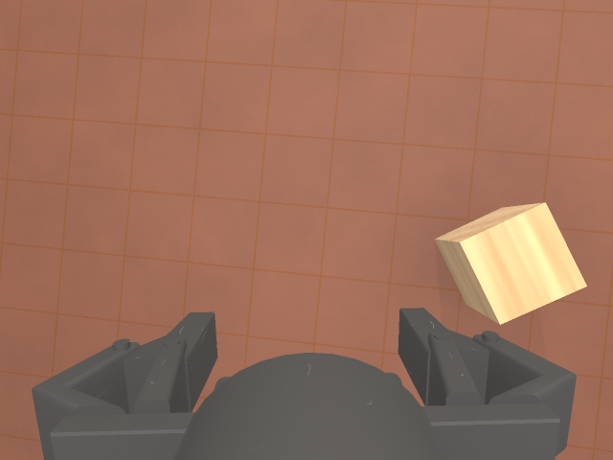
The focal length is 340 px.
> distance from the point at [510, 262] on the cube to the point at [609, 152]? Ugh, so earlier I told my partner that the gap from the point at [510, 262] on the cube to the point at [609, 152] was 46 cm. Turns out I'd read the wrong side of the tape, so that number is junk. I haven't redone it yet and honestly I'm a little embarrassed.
It comes to 8.7 cm.
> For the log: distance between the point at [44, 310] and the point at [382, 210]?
18.7 cm
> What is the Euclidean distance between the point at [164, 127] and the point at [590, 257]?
Roughly 22.1 cm in a straight line.
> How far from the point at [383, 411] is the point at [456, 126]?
The distance is about 15 cm.
